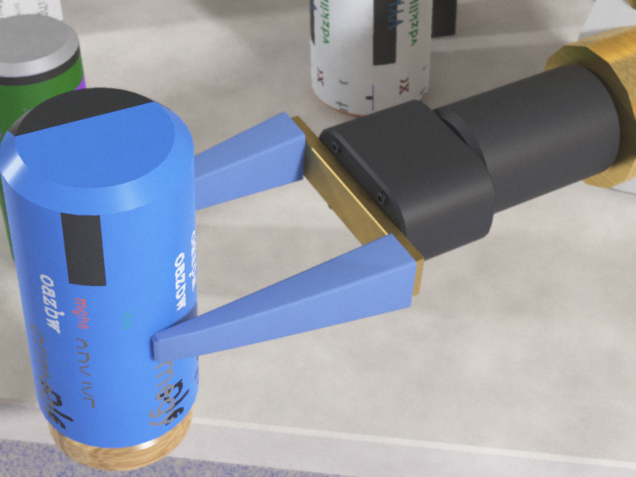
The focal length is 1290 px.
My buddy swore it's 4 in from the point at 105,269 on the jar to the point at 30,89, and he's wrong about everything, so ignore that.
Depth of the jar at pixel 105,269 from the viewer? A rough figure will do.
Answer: Measured from the camera, the jar at pixel 105,269 is 16 in away.
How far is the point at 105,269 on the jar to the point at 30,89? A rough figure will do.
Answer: The straight-line distance between the point at 105,269 on the jar and the point at 30,89 is 8 in.
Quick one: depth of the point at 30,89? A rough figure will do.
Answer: Along the camera's viewing axis, the point at 30,89 is 24 in out.
